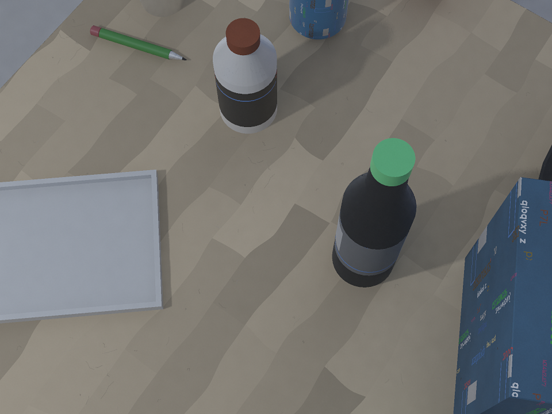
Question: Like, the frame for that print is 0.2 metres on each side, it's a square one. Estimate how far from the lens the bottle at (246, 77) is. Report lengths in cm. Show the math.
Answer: Real span ≈ 5.7 cm
Edge pixels: (214, 75), (276, 75)
Apparent span = 276 − 214 = 62 px
Focal length ≈ 830 px
Depth = focal length × real span ÷ apparent span = 830 × 5.7 ÷ 62 = 76.3 cm
